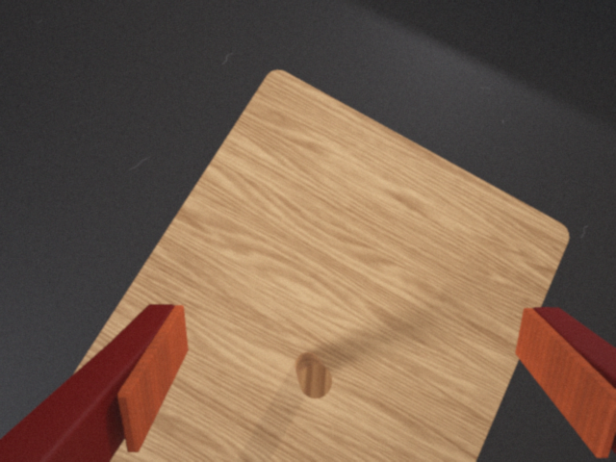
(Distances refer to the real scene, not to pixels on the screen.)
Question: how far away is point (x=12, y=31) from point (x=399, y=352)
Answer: About 40.7 centimetres.

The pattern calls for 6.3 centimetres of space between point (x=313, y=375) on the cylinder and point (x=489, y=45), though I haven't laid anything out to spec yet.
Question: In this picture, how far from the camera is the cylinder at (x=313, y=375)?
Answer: About 24 centimetres.

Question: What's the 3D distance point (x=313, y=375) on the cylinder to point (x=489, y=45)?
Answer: About 32.4 centimetres.

